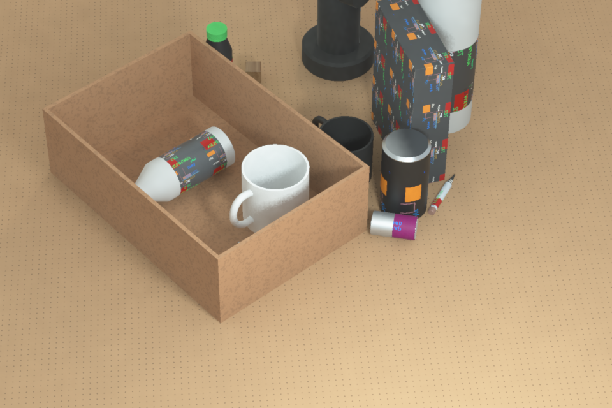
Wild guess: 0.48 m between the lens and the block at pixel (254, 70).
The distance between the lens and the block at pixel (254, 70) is 2.62 m.
